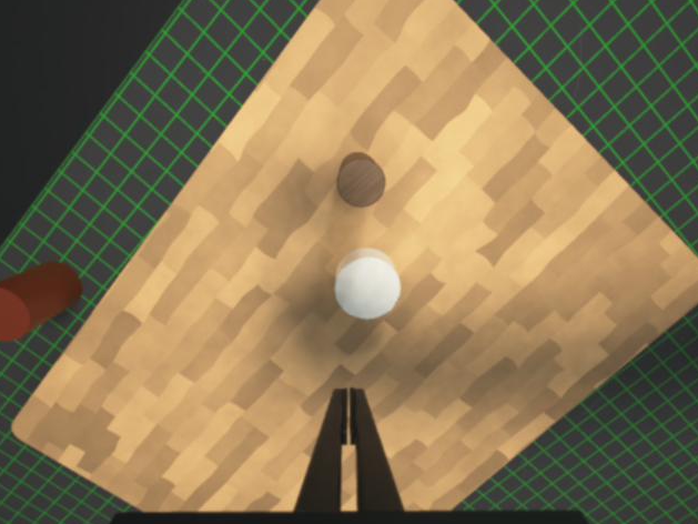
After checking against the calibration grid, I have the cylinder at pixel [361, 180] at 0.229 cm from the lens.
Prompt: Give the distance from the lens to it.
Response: That 0.229 cm doesn't fit this picture. I'd estimate 0.229 meters.

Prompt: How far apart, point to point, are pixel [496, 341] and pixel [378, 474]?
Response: 0.287 meters.

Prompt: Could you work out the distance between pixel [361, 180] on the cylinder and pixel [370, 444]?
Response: 0.155 meters.

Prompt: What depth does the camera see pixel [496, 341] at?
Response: 0.352 meters.

